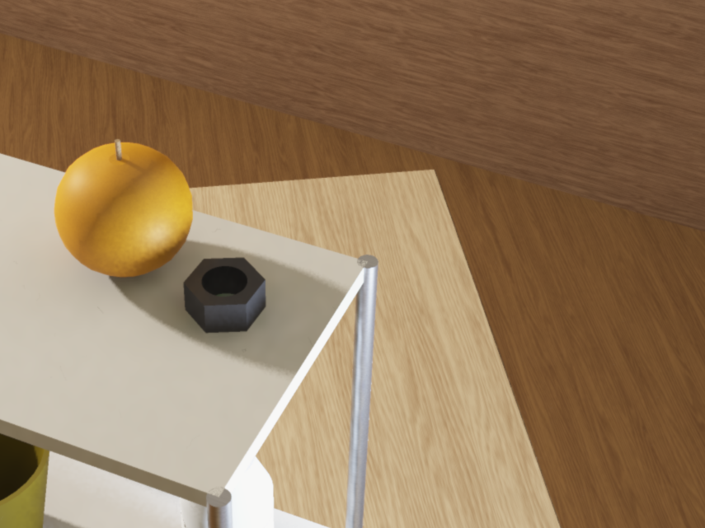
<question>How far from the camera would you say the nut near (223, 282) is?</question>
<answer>about 63.3 centimetres</answer>
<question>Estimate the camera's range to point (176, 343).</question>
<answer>about 61.1 centimetres</answer>
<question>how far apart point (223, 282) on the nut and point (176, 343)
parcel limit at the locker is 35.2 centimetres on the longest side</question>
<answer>about 4 centimetres</answer>
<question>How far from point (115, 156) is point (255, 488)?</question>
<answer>about 18.5 centimetres</answer>
